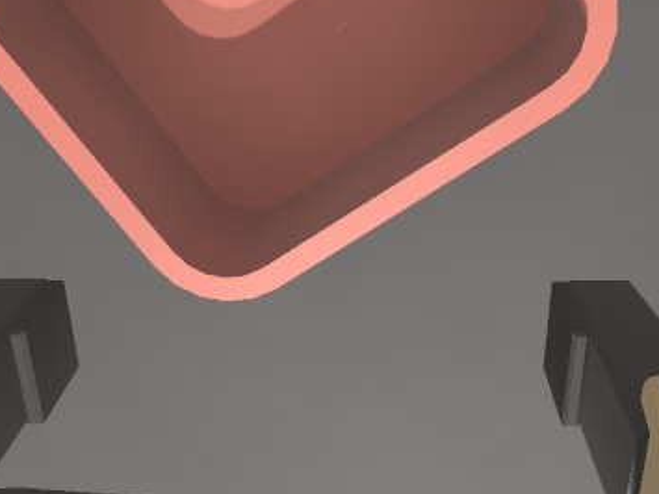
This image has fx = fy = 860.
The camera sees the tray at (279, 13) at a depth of 224 millimetres.
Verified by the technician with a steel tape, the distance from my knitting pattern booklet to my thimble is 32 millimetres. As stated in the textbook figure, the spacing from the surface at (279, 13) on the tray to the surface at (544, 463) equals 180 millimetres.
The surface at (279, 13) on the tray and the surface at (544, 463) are 180 millimetres apart.
